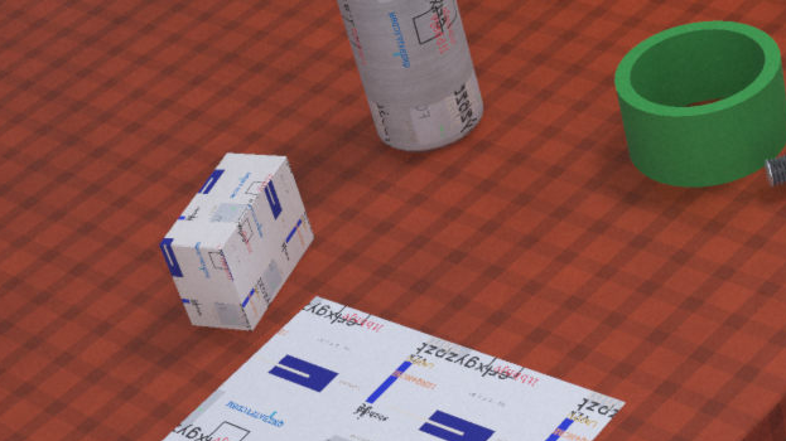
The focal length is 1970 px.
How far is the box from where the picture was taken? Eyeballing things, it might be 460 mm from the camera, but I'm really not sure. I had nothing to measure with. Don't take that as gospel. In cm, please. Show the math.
Real size ≈ 10.0 cm
Edges: (188, 314), (288, 164)
Apparent size = √((288 − 188)² + (314 − 164)²) = 180 px
Distance from the camera = focal length × real size ÷ apparent size = 1970 × 10.0 ÷ 180 = 109.4 cm
